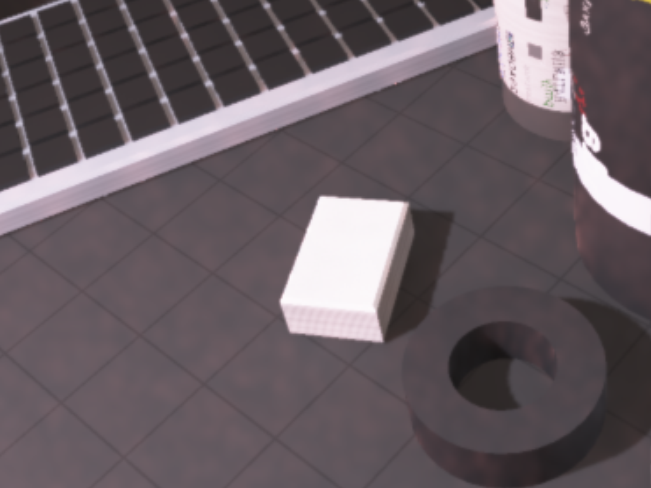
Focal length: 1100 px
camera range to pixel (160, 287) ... 40 centimetres.
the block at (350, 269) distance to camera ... 36 centimetres.
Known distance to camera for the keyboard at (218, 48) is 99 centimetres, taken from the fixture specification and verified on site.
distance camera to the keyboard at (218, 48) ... 99 centimetres.
